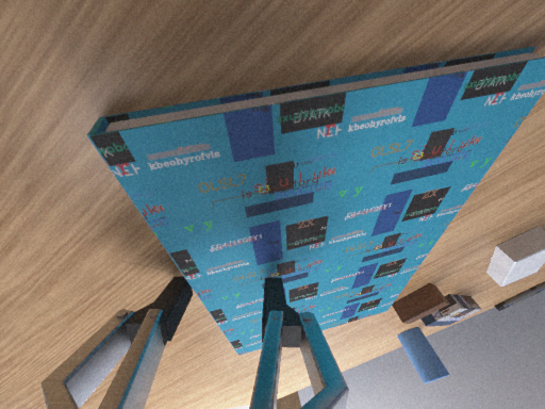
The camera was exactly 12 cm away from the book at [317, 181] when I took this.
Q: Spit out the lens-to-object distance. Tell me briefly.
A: 12 cm.
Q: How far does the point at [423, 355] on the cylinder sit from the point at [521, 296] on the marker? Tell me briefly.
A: Straight line: 28 cm.
